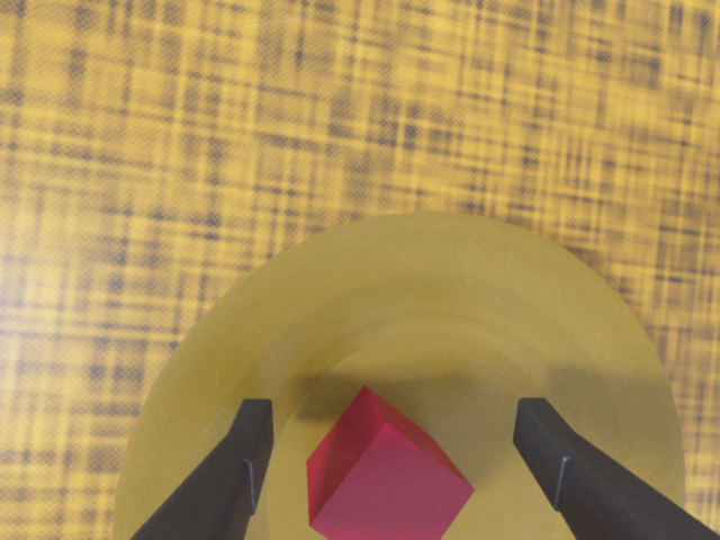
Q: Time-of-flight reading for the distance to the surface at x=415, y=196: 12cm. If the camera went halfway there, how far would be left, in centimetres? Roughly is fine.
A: 6
